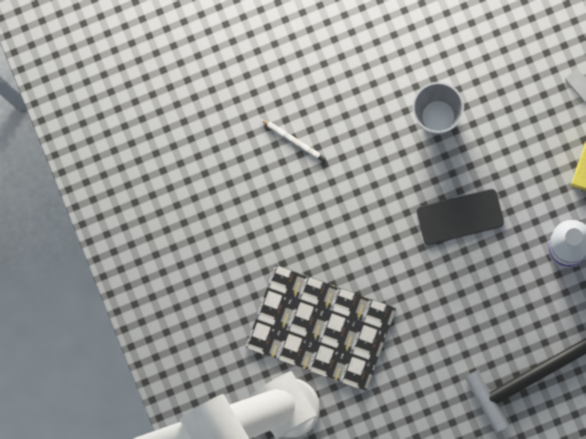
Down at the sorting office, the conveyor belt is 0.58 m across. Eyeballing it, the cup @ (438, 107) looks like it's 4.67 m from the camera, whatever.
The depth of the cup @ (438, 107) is 3.99 m.
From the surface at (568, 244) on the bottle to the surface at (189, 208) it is 0.68 m.
